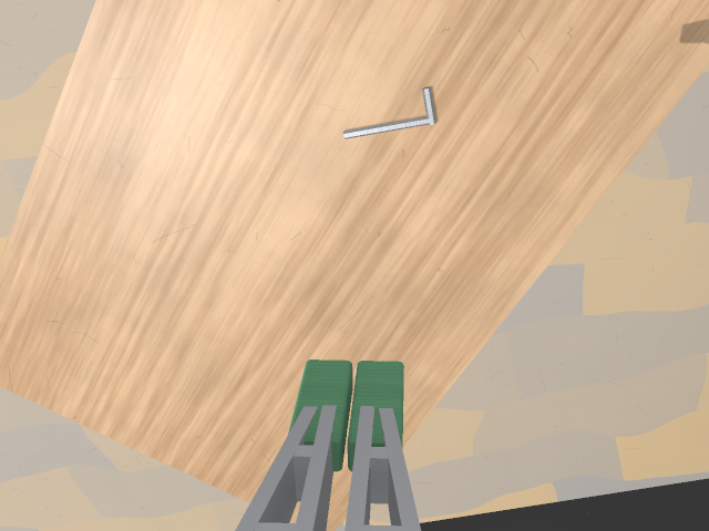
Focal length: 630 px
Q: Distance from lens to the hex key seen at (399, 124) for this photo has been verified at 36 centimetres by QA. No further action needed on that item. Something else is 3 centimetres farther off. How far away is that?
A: That would be 39 centimetres.
